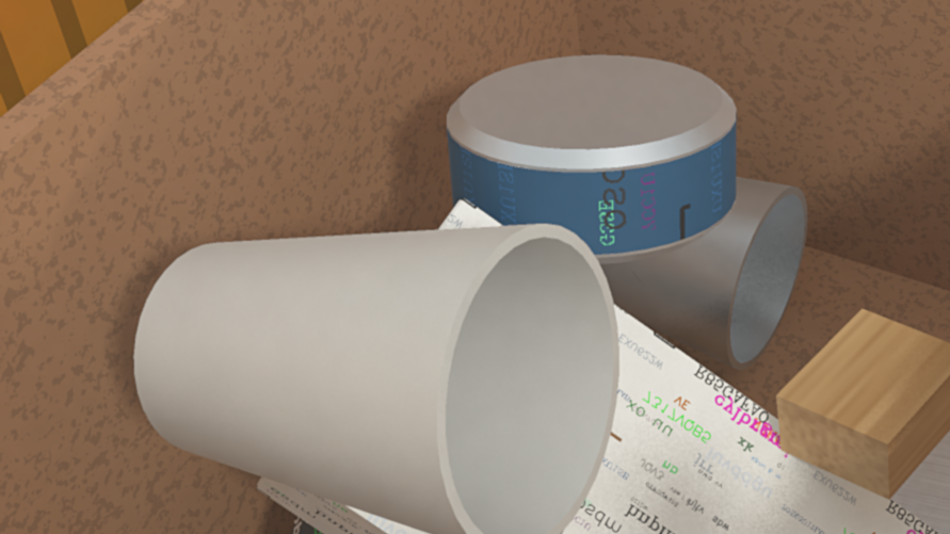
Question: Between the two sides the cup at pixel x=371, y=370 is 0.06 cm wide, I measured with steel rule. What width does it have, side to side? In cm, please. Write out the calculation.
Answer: 0.06 cm can't be right, so I'll go by the picture.
Depth ~ 37.8 cm
Edges: (369, 233), (386, 518)
Size in the image = sqrt((386 - 369)**2 + (518 - 233)**2) = 286 px
Focal length ~ 1690 px
True size = depth * size in the image / focal length = 37.8 * 286 / 1690 = 6.4 cm
